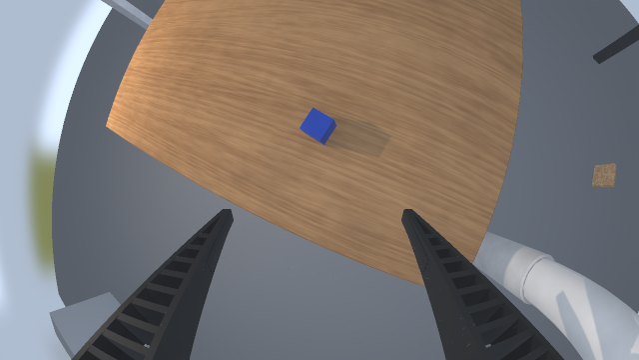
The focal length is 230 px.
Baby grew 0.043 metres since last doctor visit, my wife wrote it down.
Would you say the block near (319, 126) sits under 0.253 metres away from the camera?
Nope.
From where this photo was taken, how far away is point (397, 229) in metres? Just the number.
0.307
